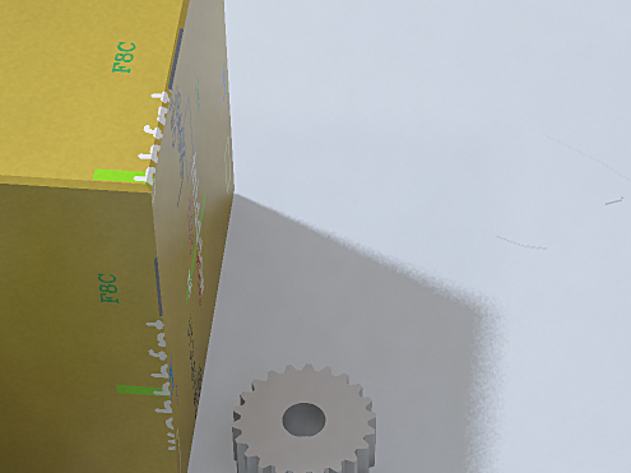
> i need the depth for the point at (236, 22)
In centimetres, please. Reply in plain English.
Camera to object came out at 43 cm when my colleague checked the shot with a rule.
I'll go with the given 43 centimetres.
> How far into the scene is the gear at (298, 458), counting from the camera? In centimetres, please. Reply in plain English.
Depth: 35.1 centimetres.
